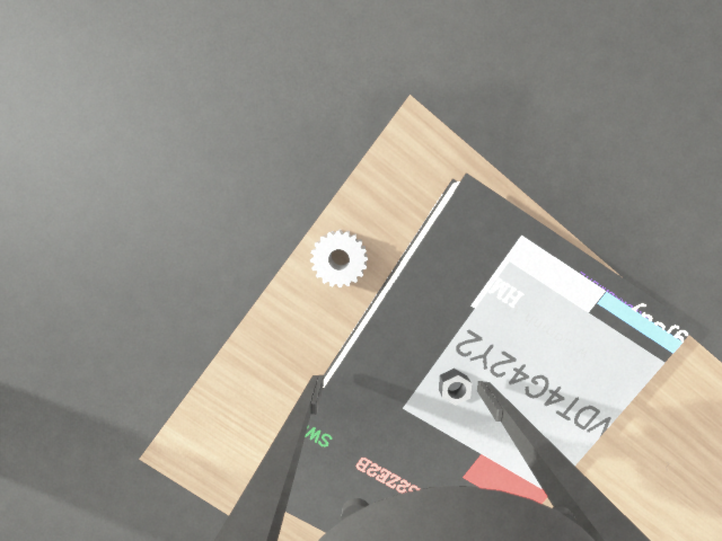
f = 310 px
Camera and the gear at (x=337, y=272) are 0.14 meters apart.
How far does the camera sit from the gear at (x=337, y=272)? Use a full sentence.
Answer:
The camera sees the gear at (x=337, y=272) at a depth of 0.14 meters.
